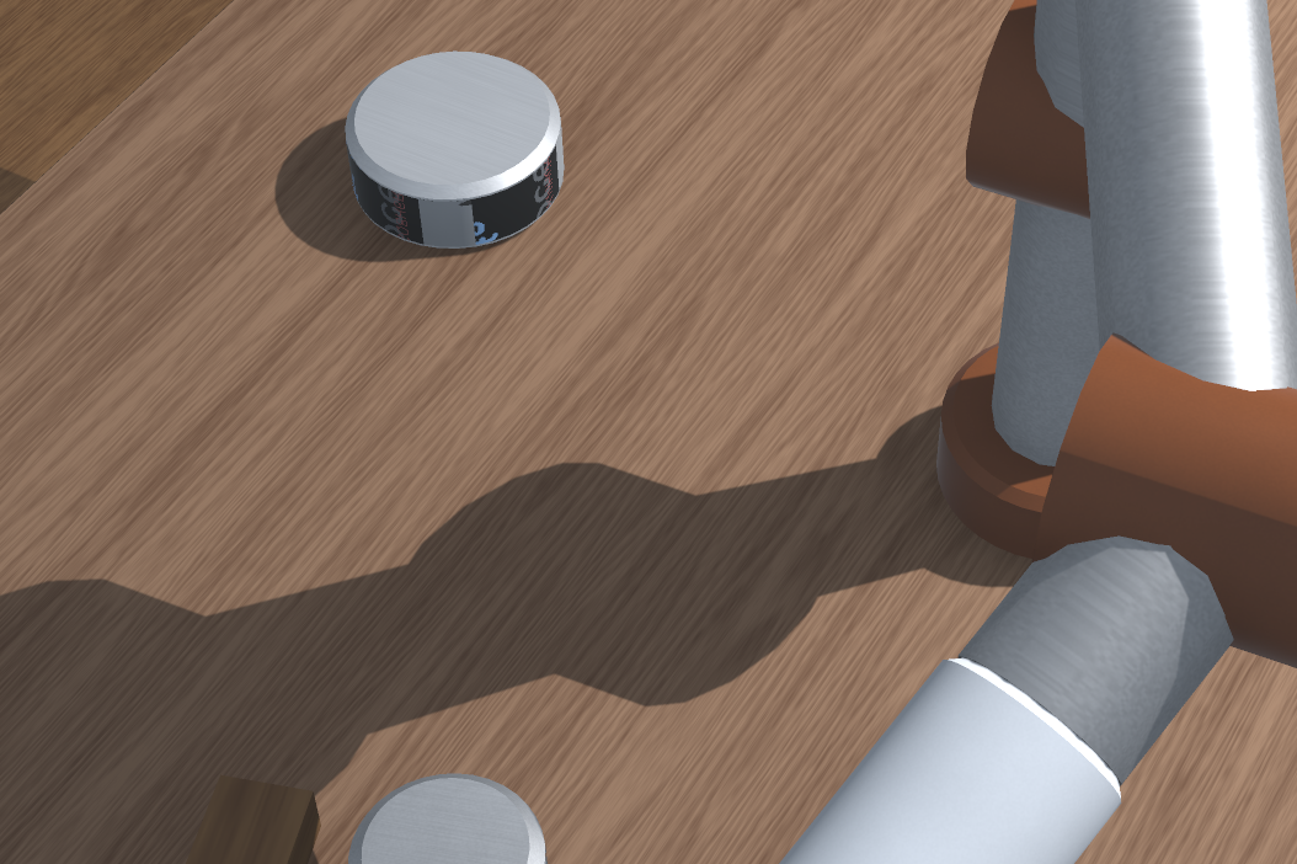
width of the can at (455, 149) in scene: 83 mm
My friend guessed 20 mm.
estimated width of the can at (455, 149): 83 mm
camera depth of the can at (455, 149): 1009 mm
